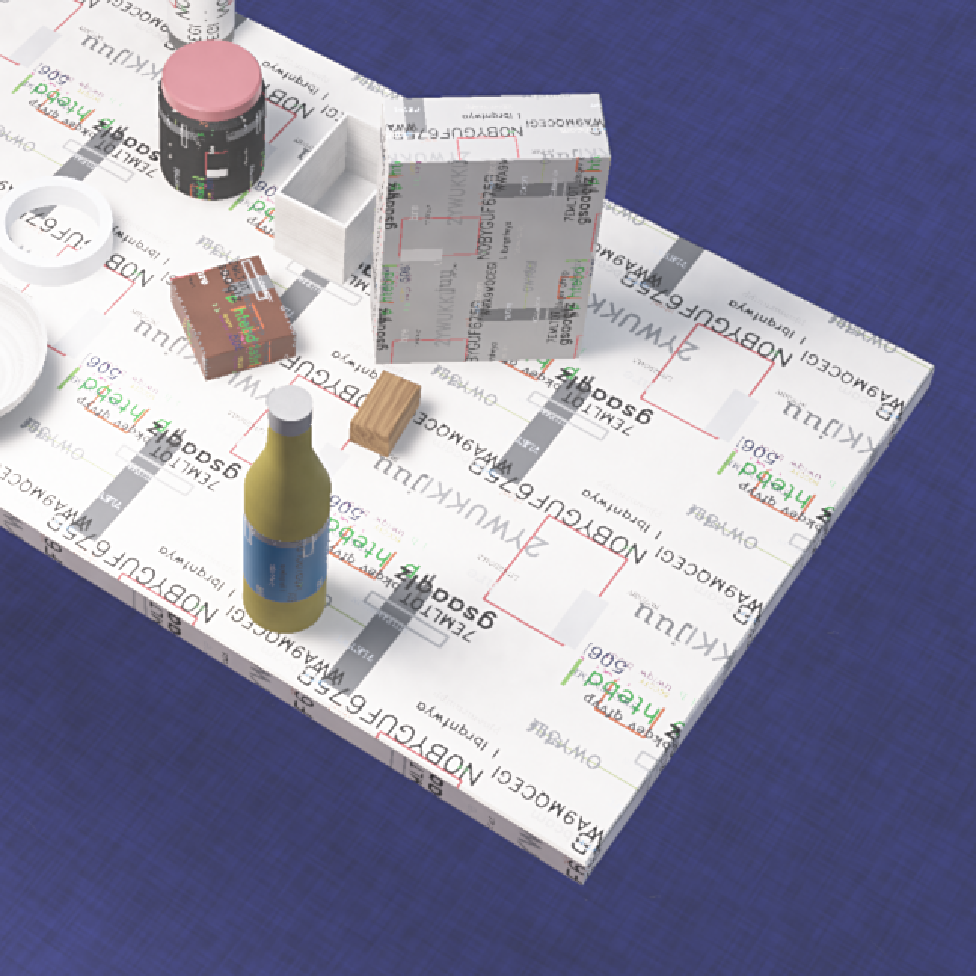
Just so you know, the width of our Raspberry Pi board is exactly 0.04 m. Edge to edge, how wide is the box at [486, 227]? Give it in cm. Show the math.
Depth ≈ 200.8 cm
Edge pixels: (374, 228), (599, 228)
Size in the image = 599 - 374 = 225 px
Focal length ≈ 2760 px
Physical size = depth · size in the image / focal length = 200.8 · 225 / 2760 = 16.4 cm
